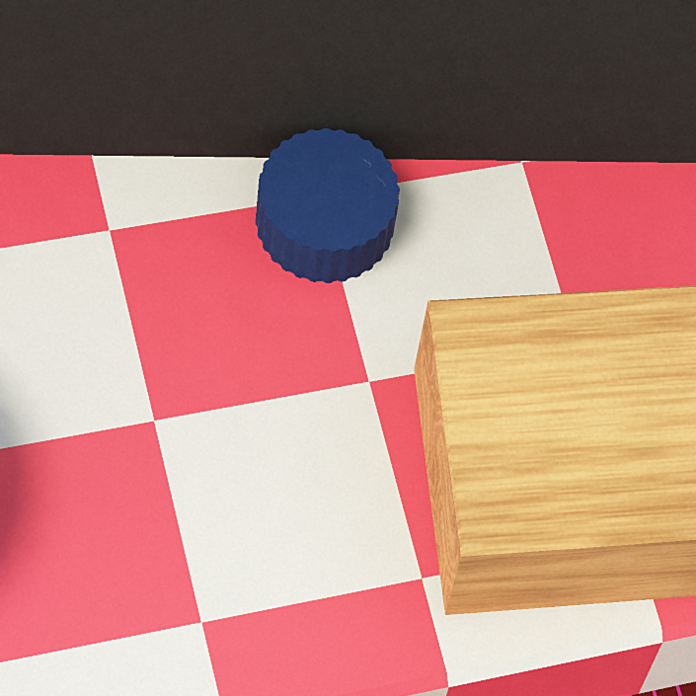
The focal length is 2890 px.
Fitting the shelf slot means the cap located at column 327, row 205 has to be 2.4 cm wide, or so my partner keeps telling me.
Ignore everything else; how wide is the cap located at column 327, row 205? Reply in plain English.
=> Maybe 2.5 cm.
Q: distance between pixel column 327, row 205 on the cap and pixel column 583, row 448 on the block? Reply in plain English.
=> 7 cm or so.
